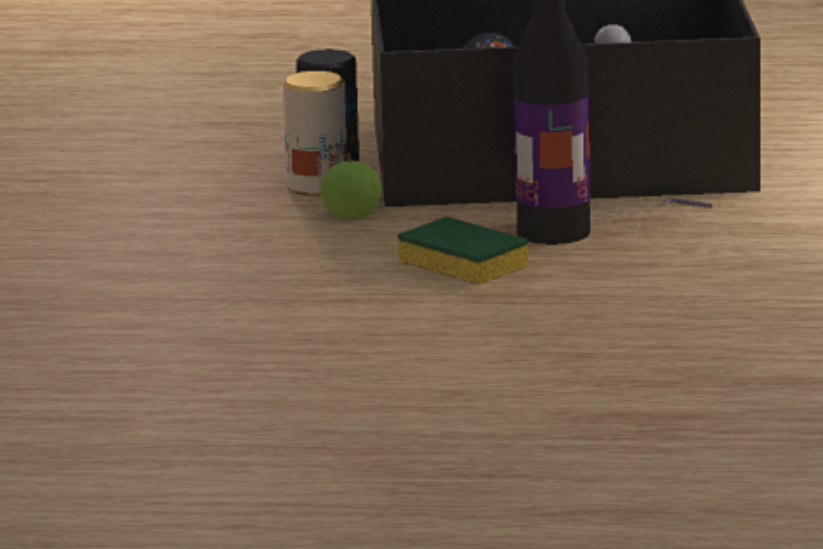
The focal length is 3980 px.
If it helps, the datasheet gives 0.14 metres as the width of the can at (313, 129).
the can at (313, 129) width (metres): 0.14
